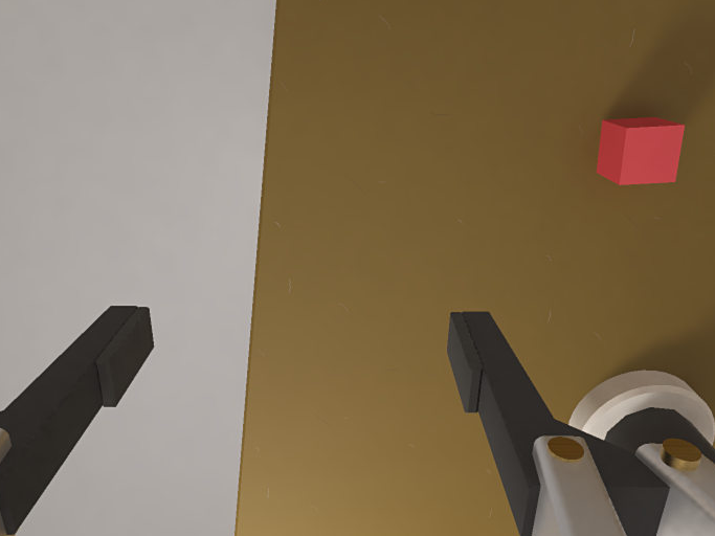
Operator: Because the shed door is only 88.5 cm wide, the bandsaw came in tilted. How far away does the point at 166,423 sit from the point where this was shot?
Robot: 136.4 cm
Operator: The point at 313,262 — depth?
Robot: 34.2 cm
